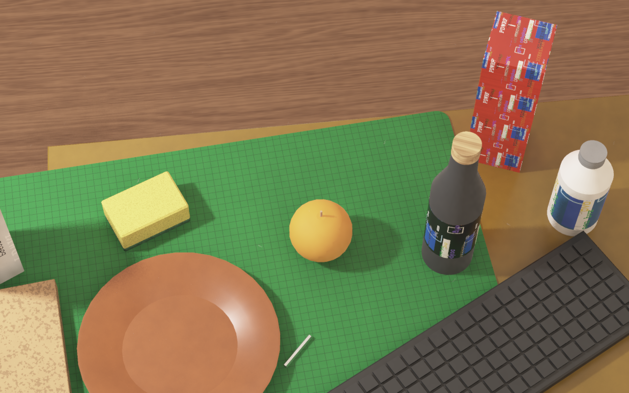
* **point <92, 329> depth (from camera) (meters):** 1.48
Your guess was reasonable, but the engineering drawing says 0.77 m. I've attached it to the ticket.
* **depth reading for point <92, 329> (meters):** 0.77
